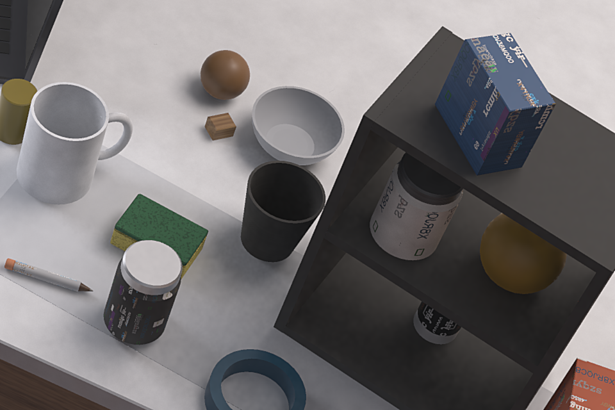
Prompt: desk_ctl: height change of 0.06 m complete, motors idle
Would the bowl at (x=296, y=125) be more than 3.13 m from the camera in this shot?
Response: no

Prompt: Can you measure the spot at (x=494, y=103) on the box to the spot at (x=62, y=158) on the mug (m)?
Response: ~0.5 m

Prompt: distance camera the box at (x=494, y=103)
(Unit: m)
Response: ~1.61 m

